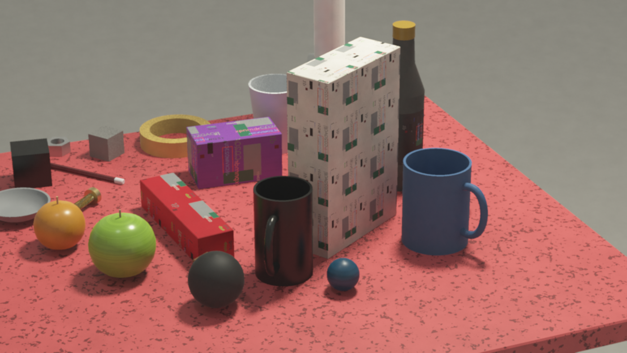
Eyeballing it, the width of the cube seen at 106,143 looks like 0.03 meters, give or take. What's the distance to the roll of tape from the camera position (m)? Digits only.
2.17
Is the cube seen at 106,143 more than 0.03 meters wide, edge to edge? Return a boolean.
True
